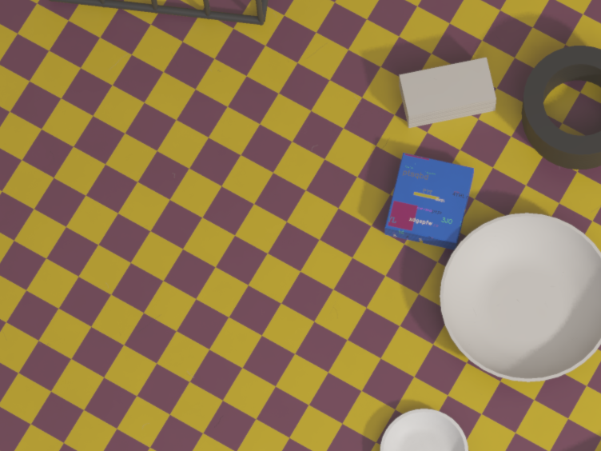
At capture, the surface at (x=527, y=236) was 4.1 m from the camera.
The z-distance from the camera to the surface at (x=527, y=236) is 4.1 m.
